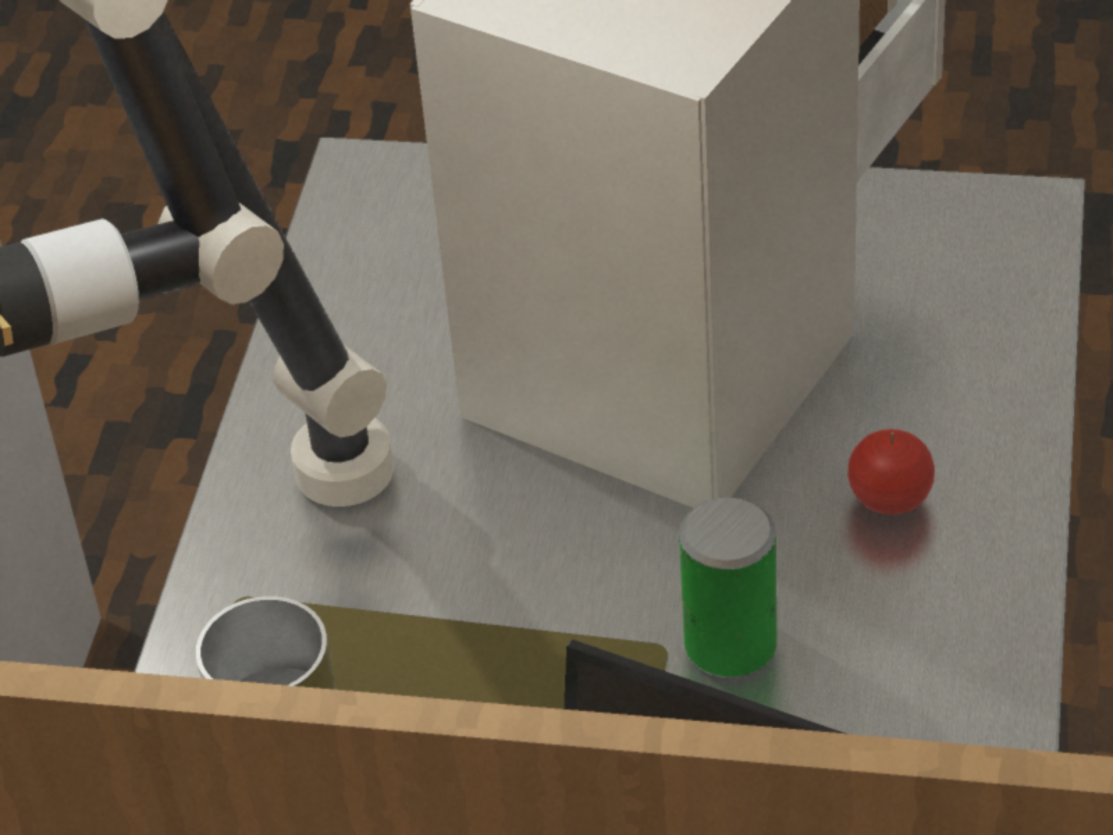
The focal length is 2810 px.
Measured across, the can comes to 0.06 meters.
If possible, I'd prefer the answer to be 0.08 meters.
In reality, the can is 0.06 meters wide.
